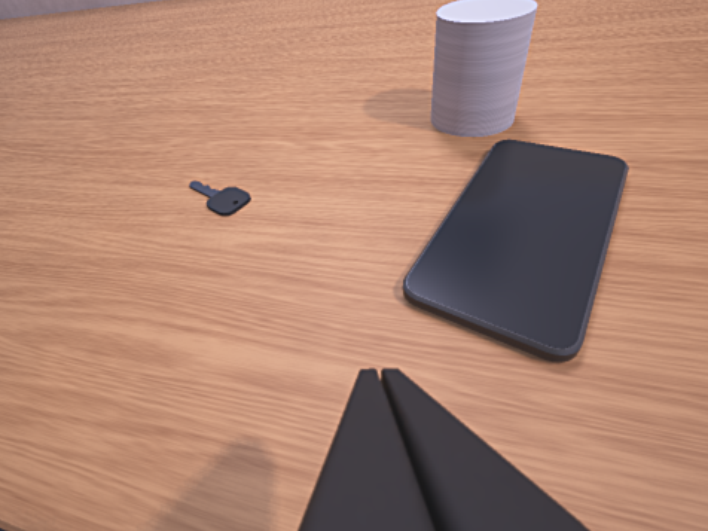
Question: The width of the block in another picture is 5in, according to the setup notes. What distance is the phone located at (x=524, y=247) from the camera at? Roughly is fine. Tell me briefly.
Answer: 8in from the camera.

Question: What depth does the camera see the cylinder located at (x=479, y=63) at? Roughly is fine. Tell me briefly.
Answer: It's 10in away.

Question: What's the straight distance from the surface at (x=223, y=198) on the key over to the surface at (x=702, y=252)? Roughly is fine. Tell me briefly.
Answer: They're about 10in apart.

